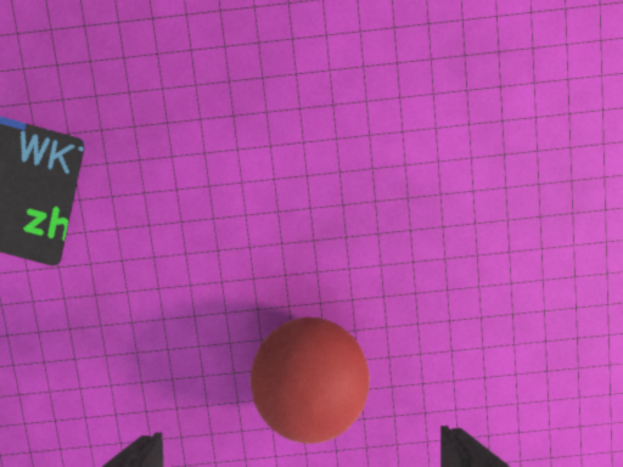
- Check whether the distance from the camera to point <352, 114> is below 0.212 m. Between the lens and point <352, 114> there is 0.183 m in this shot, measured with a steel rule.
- yes
